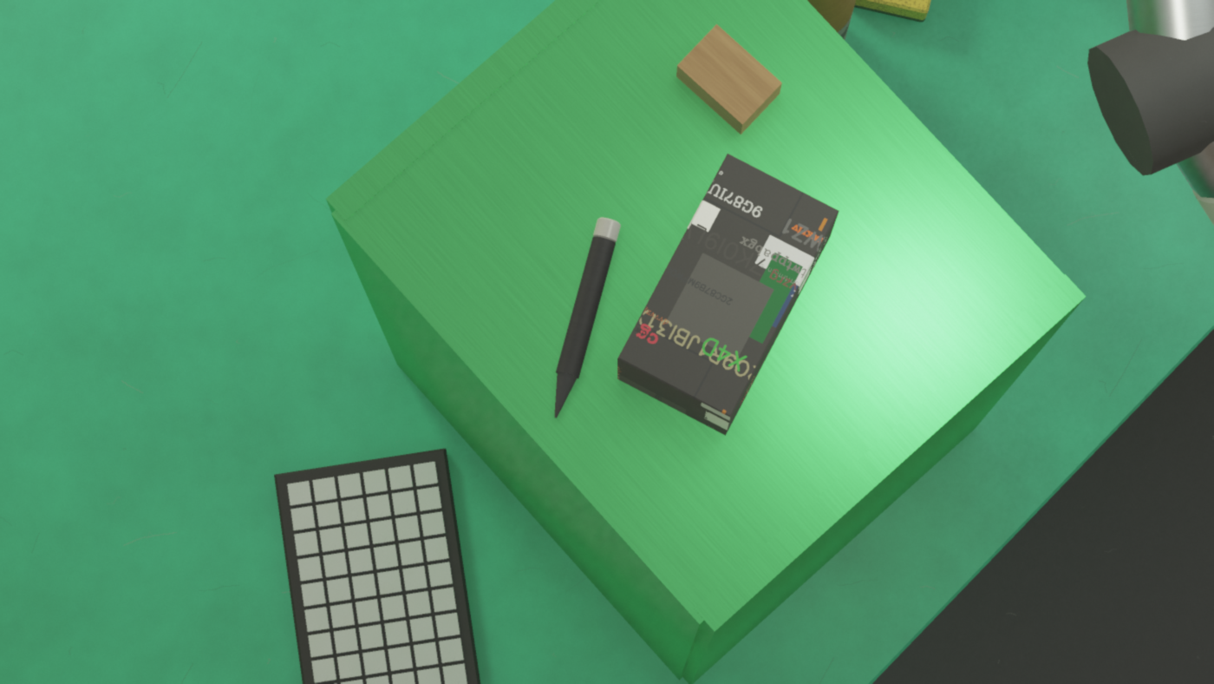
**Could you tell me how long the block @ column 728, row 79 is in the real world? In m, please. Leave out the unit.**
0.05

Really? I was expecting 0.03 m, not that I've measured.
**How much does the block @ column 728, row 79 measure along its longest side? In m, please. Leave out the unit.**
0.05

